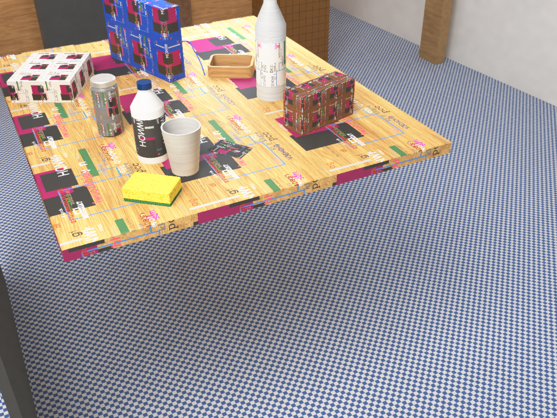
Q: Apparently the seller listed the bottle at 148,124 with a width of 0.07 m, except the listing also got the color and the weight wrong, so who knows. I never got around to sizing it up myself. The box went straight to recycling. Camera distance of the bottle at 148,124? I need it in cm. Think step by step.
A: Real span ≈ 6.7 cm
Edge pixels: (132, 123), (165, 119)
Span in the image = √((165 − 132)² + (123 − 119)²) = 33 px
Focal length ≈ 640 px
Depth = focal length × real span ÷ span in the image = 640 × 6.7 ÷ 33 = 129.9 cm
